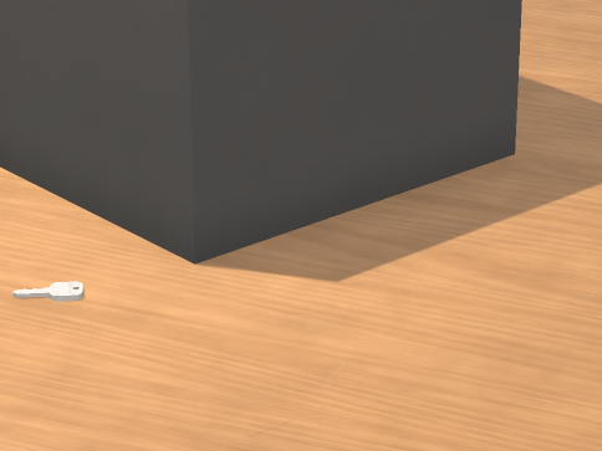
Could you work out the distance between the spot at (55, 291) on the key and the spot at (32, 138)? Around 0.19 m.
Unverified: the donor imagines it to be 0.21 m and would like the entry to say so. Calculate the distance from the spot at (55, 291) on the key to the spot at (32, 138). Around 0.19 m.
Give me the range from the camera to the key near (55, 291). Around 1.24 m.
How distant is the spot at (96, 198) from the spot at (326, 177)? Around 0.16 m.
